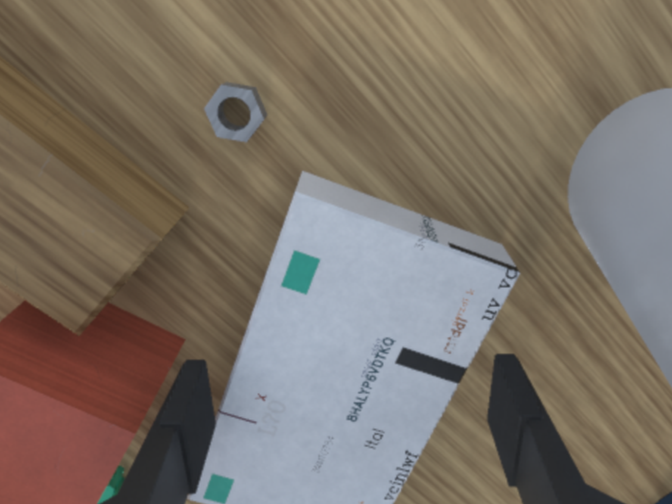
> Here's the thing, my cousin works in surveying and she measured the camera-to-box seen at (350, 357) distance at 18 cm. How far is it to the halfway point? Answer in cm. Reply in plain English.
That would be 9 cm.
